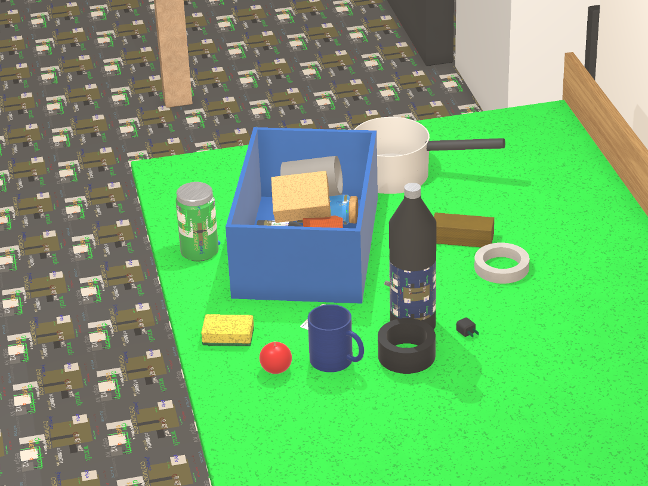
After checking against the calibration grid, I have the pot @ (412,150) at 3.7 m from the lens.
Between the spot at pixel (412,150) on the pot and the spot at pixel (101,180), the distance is 1.5 m.
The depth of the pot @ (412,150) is 3.7 m.
